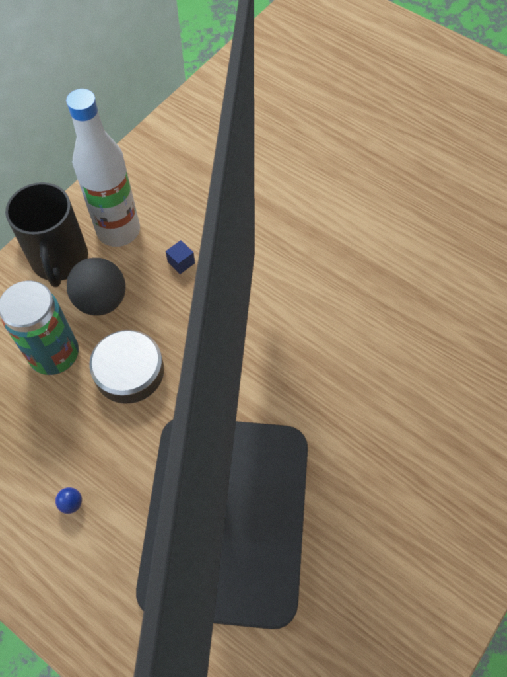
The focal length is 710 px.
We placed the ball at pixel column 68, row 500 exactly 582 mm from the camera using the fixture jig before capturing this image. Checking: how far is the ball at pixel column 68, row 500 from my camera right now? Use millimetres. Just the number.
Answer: 582
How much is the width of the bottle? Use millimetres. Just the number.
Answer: 44
